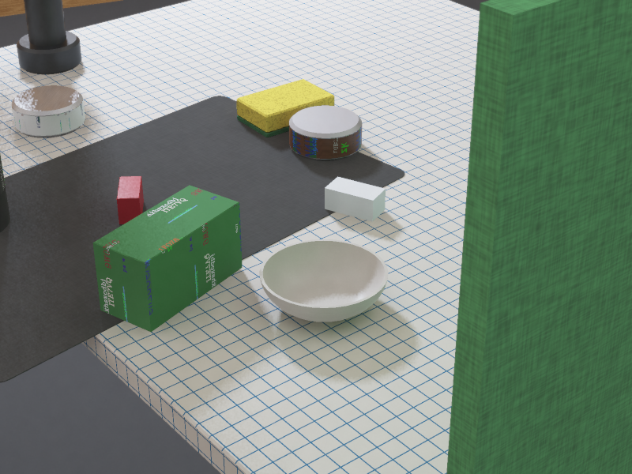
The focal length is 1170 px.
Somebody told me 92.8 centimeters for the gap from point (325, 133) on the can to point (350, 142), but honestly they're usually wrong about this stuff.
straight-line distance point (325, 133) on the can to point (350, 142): 3.2 centimeters
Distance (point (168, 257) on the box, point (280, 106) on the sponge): 41.5 centimeters
